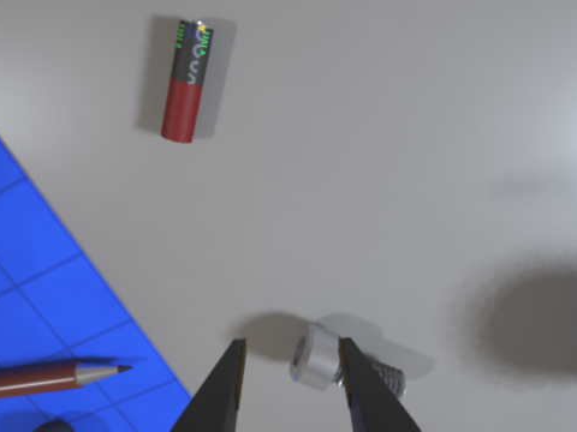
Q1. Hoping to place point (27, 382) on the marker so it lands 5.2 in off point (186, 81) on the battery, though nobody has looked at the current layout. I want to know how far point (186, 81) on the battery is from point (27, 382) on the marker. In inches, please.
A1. 7.7 in.

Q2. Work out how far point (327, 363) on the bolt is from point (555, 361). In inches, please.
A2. 5.3 in.

